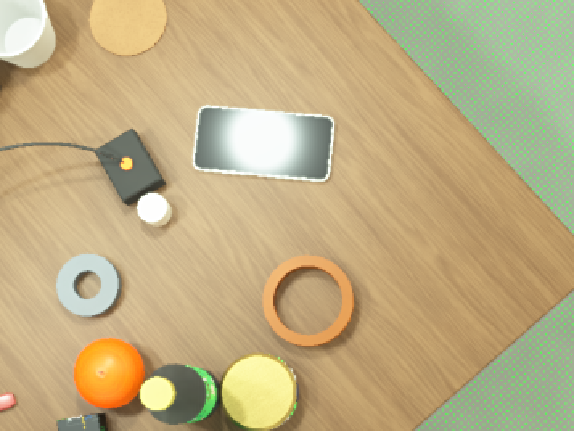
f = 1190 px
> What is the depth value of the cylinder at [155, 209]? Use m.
1.31 m
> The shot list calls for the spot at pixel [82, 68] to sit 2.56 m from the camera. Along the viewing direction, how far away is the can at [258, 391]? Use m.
1.28 m
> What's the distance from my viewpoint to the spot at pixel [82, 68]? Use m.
1.38 m
